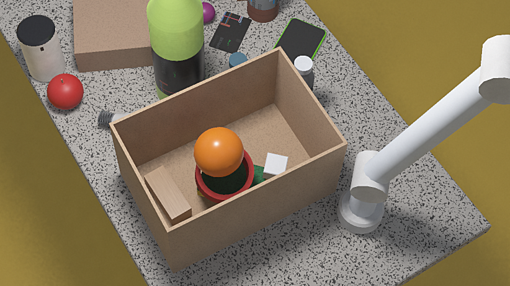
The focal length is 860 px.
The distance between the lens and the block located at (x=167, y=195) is 1.39 meters.
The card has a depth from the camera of 1.6 meters.
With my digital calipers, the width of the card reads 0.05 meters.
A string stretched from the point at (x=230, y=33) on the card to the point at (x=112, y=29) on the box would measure 0.21 meters.
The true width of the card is 0.05 meters.
